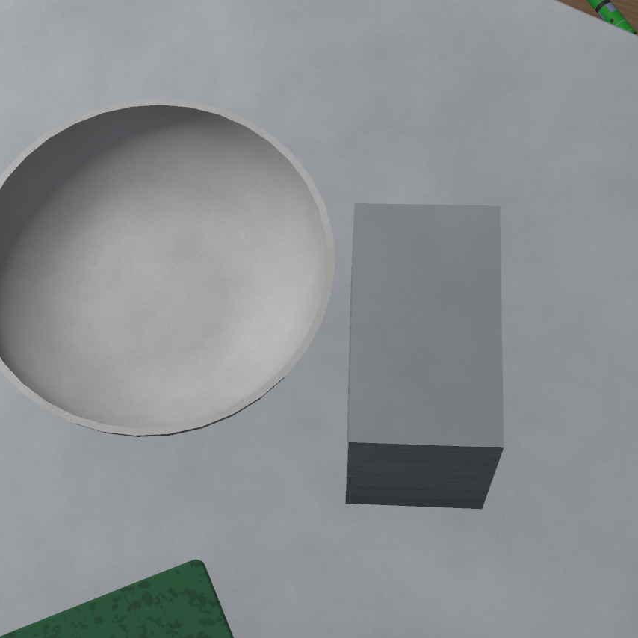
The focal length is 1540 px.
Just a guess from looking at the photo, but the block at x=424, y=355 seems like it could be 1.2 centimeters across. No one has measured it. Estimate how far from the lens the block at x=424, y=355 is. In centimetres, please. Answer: about 54.6 centimeters
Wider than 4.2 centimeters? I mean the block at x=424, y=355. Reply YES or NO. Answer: YES
